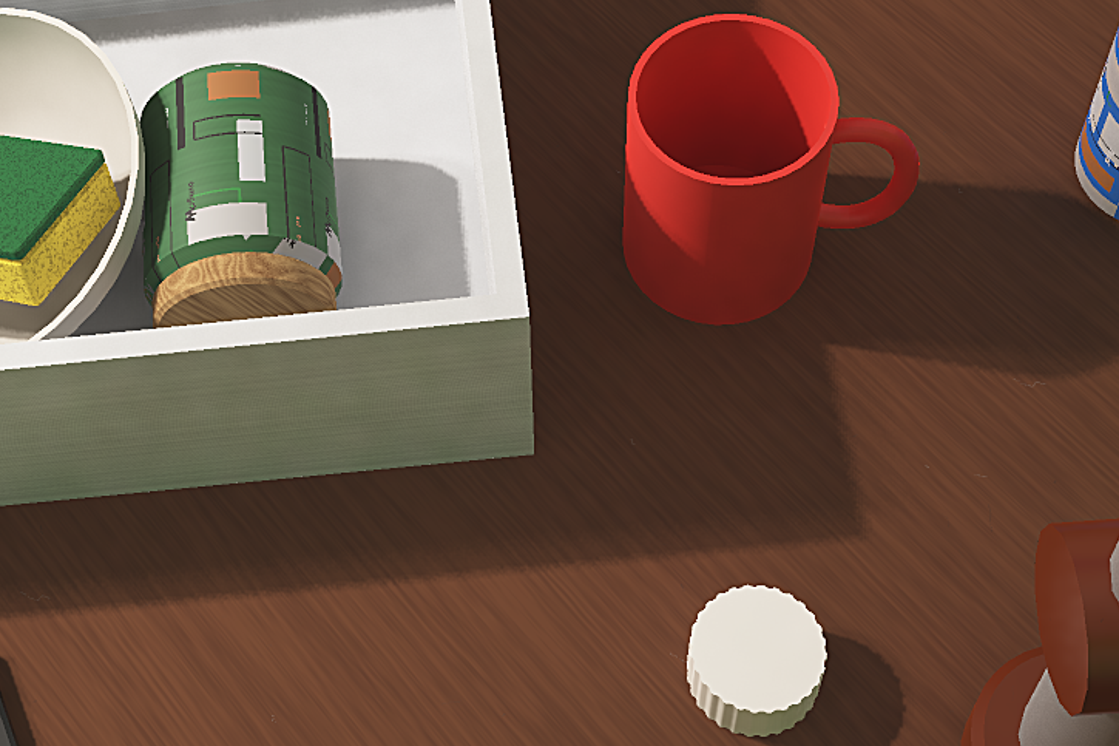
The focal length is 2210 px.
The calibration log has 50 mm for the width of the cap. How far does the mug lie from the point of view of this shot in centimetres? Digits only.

96

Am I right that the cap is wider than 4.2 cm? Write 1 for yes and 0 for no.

1

